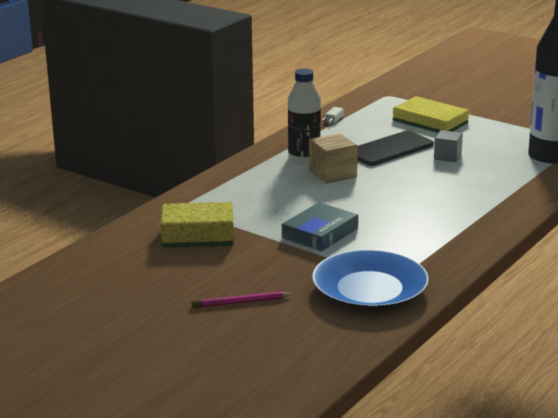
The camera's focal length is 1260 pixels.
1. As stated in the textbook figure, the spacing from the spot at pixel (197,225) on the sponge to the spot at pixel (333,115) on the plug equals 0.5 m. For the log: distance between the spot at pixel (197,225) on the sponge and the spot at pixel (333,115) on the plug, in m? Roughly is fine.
0.5 m
